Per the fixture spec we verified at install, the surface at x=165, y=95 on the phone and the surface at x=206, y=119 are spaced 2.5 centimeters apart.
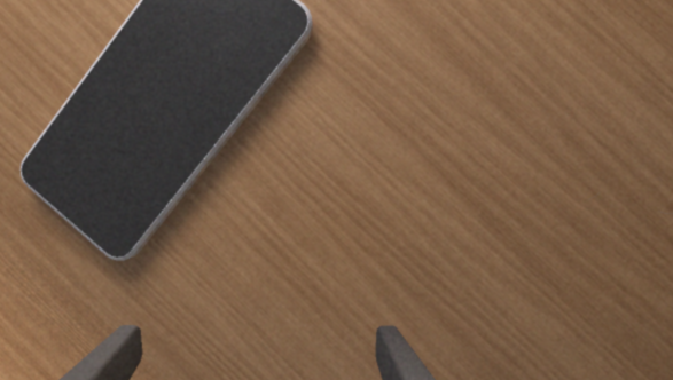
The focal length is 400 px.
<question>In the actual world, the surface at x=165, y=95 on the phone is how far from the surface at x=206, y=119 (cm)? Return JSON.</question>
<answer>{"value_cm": 2.5}</answer>
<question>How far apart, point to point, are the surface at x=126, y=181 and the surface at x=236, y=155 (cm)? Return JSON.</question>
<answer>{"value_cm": 5.9}</answer>
